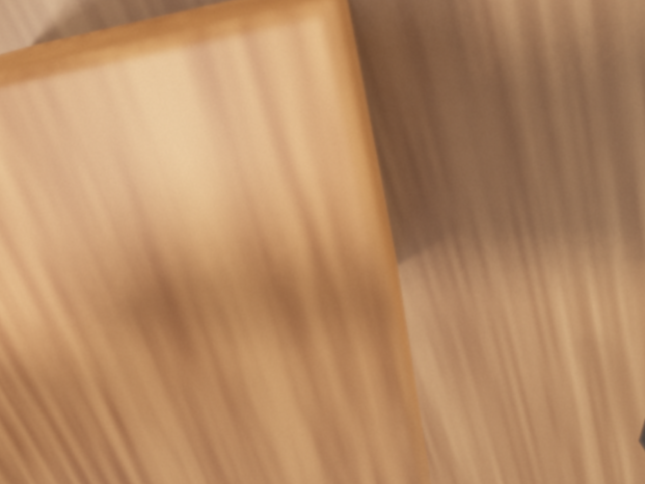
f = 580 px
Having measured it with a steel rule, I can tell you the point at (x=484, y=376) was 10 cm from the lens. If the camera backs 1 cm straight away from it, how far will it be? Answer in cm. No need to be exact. 11
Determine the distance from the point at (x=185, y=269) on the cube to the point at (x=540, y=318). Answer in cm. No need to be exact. 7
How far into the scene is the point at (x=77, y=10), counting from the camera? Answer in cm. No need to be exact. 8
